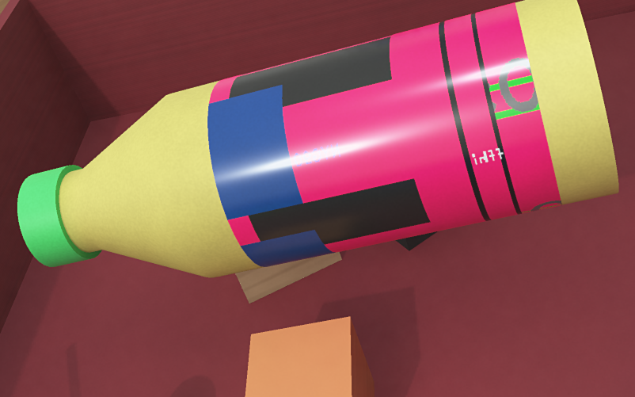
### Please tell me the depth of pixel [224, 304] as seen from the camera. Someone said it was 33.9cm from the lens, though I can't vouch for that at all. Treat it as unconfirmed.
About 32.5cm.

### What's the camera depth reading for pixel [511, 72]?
About 22.6cm.

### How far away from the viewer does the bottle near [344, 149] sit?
About 23.6cm.

